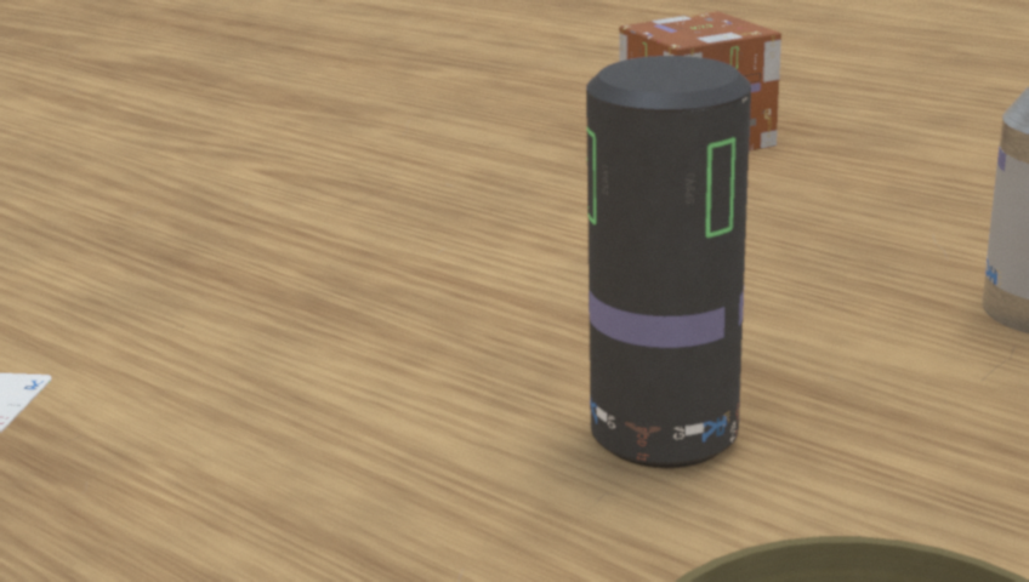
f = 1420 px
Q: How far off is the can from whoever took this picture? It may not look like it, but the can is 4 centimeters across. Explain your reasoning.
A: Actual size: about 4.0 cm (your figure)
Endpoints: (589, 261), (744, 261)
Size in pixels = 744 - 589 = 155 px
Depth = focal length * actual size / size in pixels = 1420 * 4.0 / 155 = 36.6 cm
